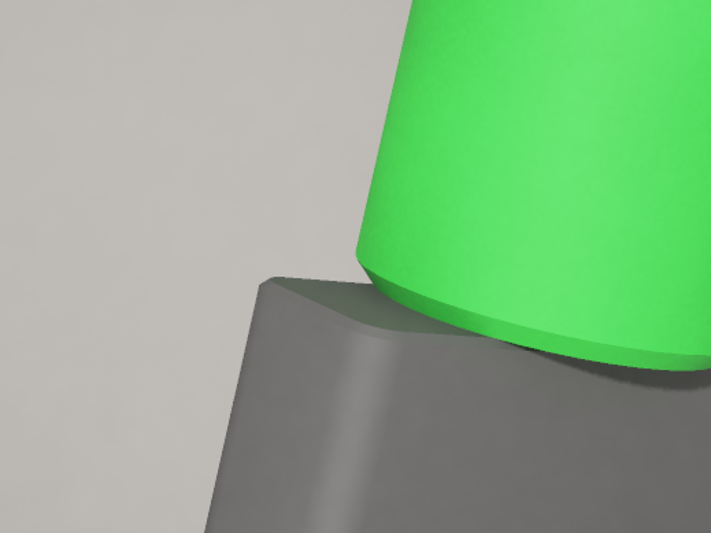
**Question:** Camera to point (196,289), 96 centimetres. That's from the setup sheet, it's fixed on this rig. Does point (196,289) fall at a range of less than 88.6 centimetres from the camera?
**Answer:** No

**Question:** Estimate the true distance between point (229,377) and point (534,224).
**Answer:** Around 42.7 centimetres

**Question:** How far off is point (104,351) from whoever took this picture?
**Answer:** Around 96 centimetres

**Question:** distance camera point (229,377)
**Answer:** Around 95.8 centimetres

